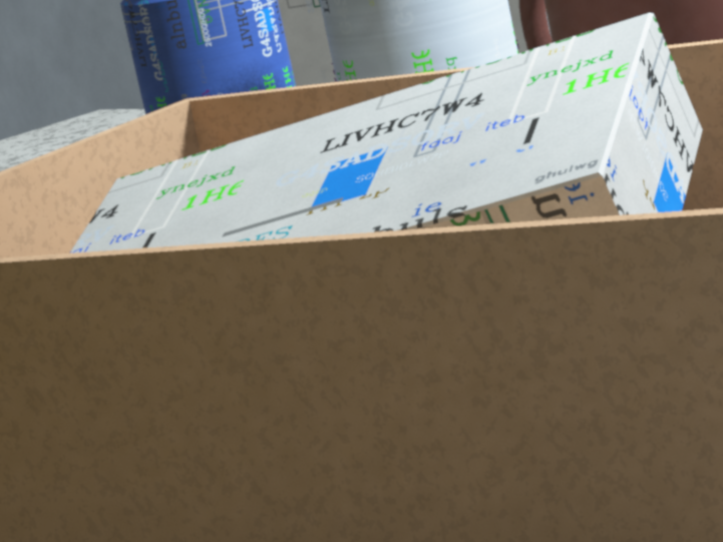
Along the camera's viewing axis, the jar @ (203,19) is 115.3 cm out.
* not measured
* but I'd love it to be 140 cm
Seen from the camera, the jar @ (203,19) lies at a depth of 115.3 cm.
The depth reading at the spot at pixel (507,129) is 64.3 cm.
